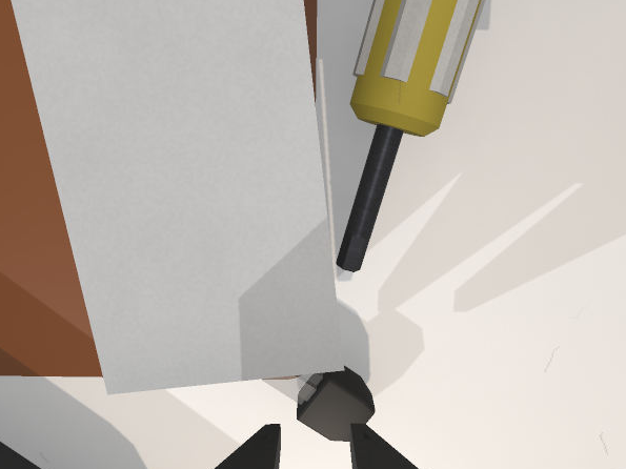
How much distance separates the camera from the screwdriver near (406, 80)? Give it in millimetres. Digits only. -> 100
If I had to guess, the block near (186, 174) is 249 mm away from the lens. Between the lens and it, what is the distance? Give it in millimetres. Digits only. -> 77
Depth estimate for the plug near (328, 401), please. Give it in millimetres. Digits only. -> 130
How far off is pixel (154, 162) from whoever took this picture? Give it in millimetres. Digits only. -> 77
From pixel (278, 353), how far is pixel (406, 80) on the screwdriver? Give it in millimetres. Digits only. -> 67
